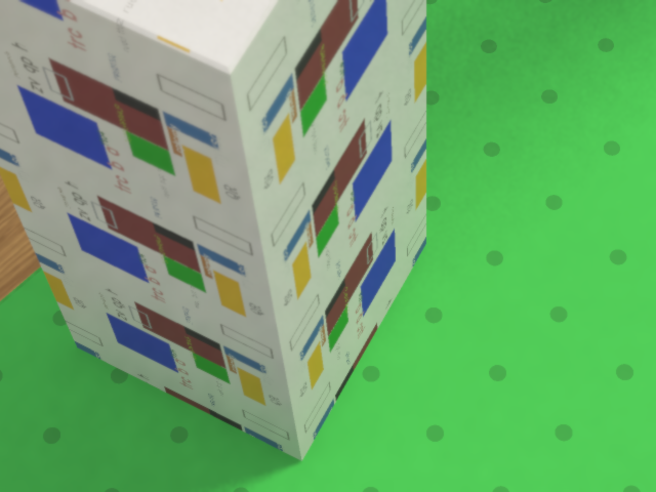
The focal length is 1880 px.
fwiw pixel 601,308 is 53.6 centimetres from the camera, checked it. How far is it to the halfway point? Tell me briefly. Going by the figure you gave, it's 26.8 centimetres.
